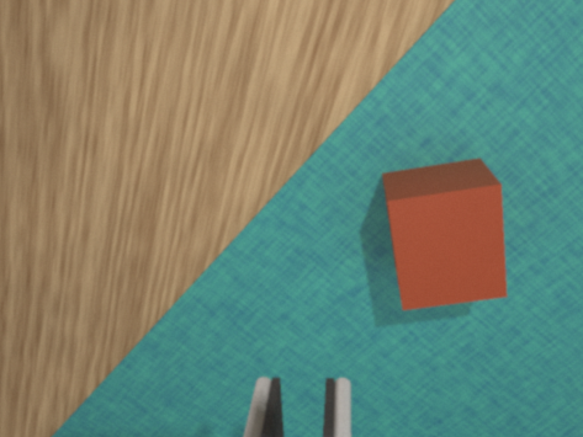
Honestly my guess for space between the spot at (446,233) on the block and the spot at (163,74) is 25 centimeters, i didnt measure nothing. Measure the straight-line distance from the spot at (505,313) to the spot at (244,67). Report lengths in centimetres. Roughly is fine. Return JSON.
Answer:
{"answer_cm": 18}
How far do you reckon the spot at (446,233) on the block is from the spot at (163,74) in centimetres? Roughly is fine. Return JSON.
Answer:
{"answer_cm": 14}
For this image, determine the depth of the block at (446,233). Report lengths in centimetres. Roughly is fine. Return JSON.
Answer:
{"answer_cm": 21}
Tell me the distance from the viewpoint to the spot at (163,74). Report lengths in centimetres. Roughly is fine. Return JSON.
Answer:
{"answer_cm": 24}
